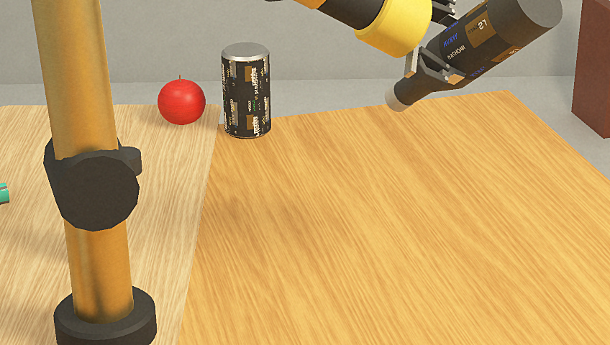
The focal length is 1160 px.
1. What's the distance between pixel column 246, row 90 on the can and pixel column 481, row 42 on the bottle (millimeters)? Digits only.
520
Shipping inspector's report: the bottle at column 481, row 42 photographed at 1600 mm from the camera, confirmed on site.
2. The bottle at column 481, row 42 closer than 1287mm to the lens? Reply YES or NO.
NO
